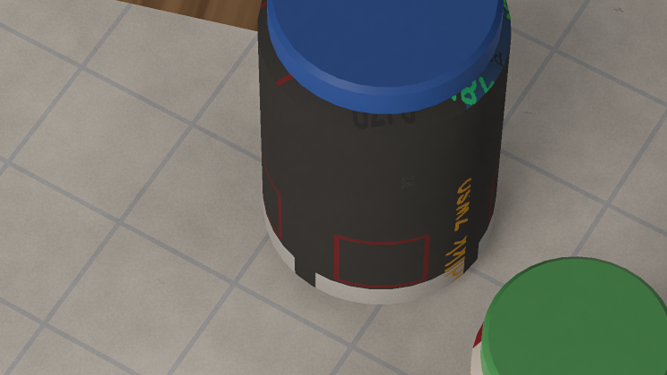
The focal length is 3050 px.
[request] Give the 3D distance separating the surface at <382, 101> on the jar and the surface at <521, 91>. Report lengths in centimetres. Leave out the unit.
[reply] 17.3
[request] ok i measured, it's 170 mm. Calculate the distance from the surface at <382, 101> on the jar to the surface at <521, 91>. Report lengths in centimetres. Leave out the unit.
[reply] 17
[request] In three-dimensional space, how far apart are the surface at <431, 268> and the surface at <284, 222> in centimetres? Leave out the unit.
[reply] 5.4
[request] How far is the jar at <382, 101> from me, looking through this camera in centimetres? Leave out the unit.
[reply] 97.3
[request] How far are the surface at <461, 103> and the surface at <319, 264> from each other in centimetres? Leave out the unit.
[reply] 10.8
